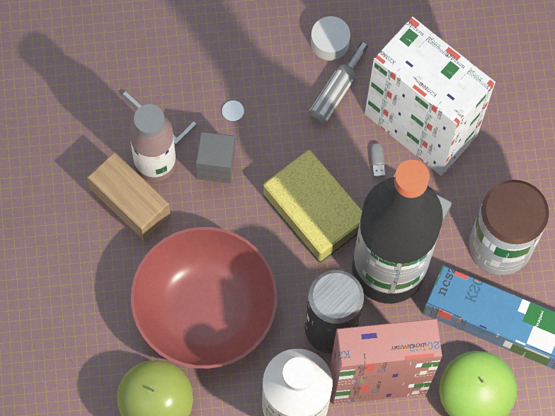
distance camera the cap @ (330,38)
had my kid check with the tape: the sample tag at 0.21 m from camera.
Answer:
The camera is 2.07 m from the cap @ (330,38).
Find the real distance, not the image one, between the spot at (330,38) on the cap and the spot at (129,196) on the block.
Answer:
Around 0.28 m, point to point.
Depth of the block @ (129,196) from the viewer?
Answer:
It's about 2 m away.
